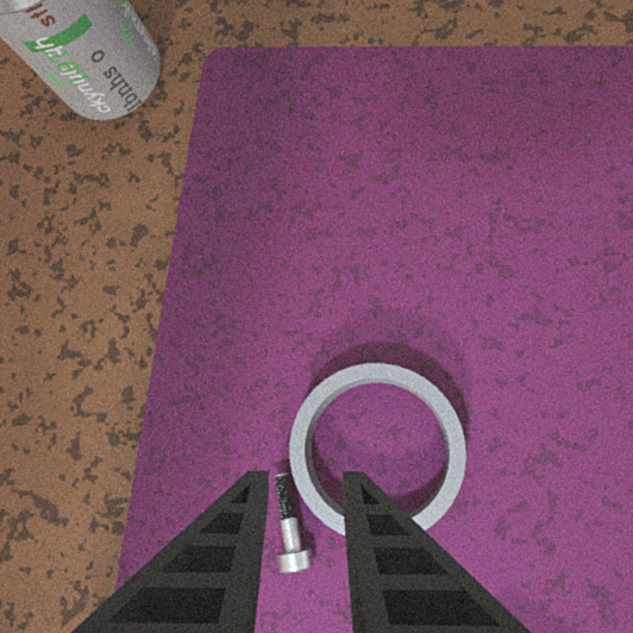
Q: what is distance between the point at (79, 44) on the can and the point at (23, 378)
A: 20.6 centimeters
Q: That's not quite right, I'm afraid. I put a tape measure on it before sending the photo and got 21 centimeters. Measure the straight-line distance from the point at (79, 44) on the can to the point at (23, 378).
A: 21 centimeters
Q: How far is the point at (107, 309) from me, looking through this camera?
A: 37.6 centimeters
